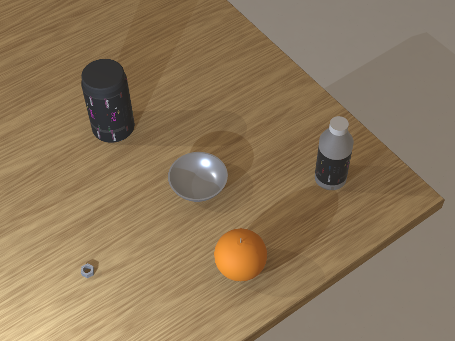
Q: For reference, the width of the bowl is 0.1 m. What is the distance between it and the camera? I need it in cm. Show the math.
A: Actual size ≈ 10.0 cm, as given
Edge pixels: (168, 176), (227, 176)
Size in pixels = 227 − 168 = 59 px
Focal length ≈ 790 px
Distance from the camera = focal length × actual size / size in pixels = 790 × 10.0 / 59 = 133.9 cm
